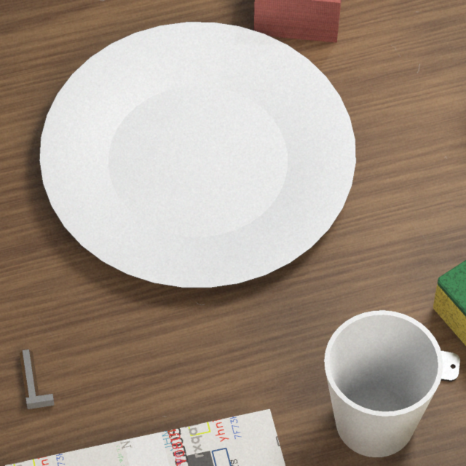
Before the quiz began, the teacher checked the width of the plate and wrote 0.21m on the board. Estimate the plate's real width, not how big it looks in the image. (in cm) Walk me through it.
Real size = 21.0 cm (given)
There's nothing to calculate: the width is 21.0 cm.
